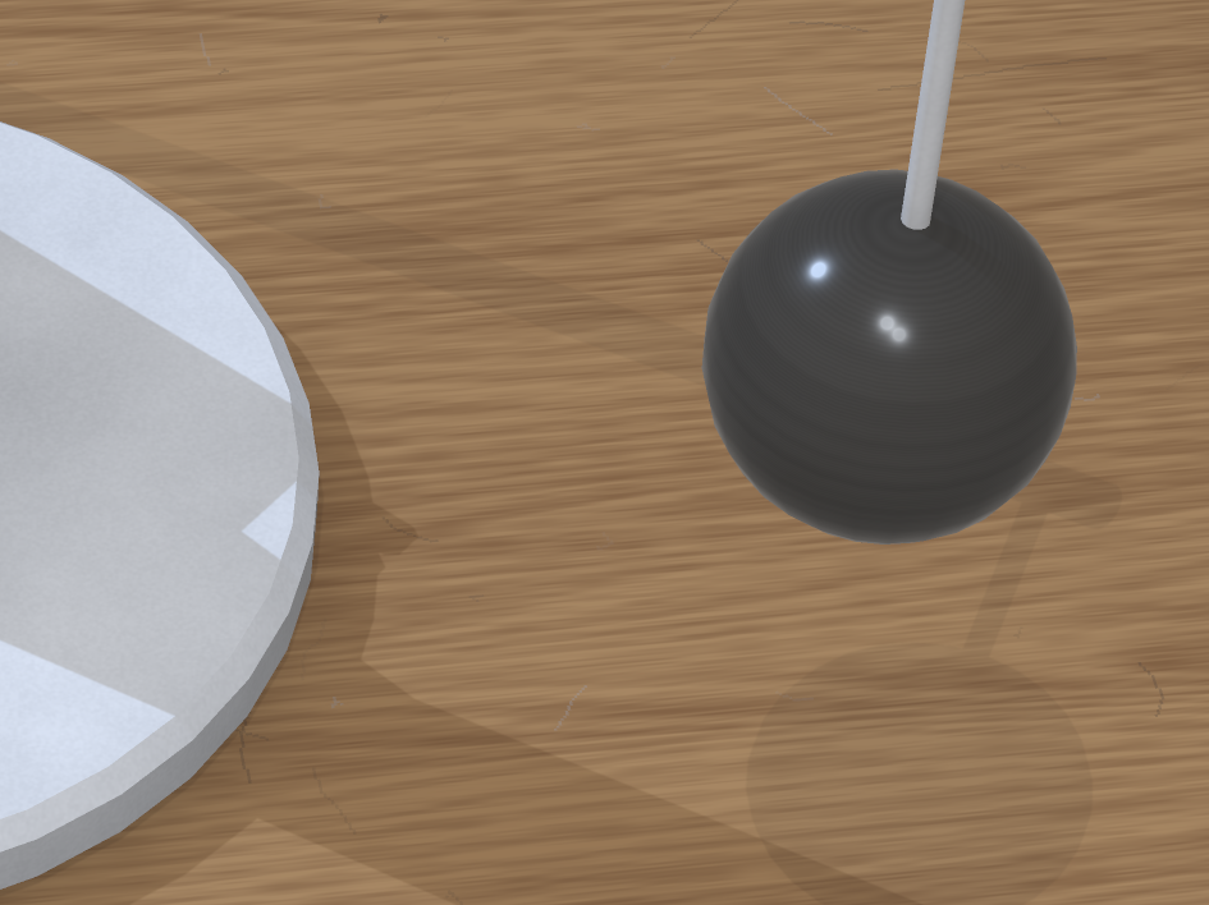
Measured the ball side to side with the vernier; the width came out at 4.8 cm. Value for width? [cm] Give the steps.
True size = 4.8 cm, as given
So the width is 4.8 cm.
